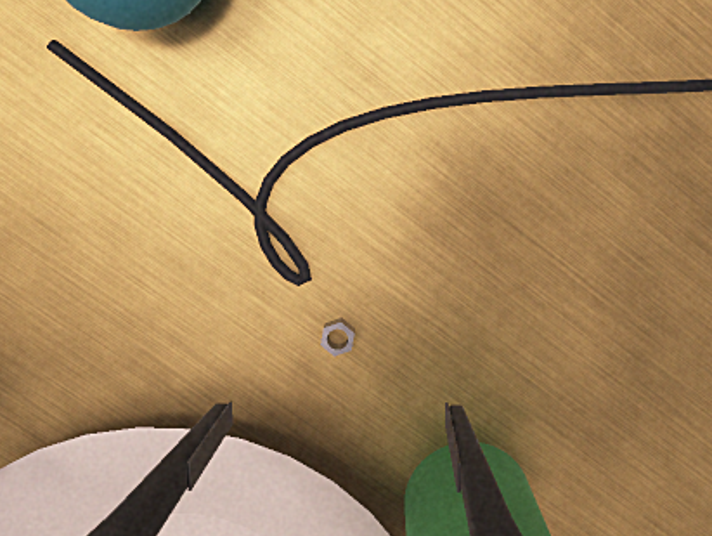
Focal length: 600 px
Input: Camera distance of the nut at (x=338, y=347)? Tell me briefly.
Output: Roughly 10 inches.
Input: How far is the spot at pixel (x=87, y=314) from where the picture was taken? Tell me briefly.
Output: Close to 10.3 inches.
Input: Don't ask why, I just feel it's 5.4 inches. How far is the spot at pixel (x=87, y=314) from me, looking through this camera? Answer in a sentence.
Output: I'd say 10.3 inches.
